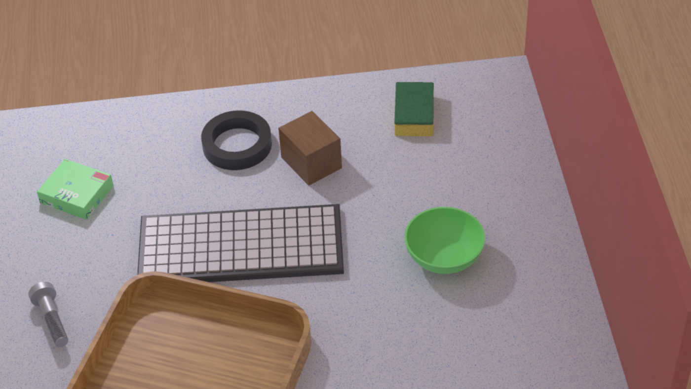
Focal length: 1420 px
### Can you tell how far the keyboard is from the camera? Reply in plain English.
The keyboard is at a depth of 2.1 metres.

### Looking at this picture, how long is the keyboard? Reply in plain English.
The overall length of the keyboard works out to 0.3 metres.

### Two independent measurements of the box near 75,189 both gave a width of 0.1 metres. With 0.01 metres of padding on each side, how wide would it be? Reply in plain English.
That would be 0.12 metres.

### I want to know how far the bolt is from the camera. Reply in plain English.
The range from the camera to the bolt is 2.15 metres.

